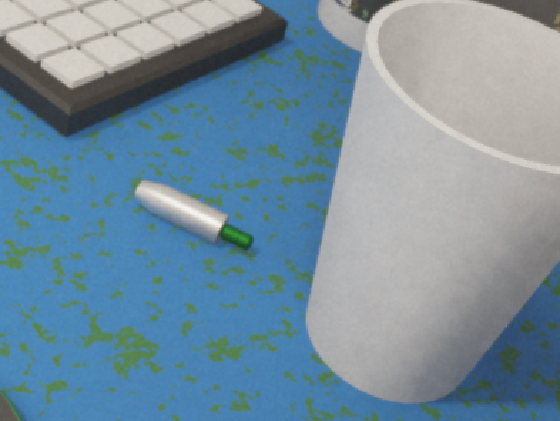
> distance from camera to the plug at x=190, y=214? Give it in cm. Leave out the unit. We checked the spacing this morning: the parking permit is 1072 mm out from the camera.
33.5
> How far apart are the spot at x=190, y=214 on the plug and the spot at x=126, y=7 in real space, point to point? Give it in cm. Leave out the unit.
11.9
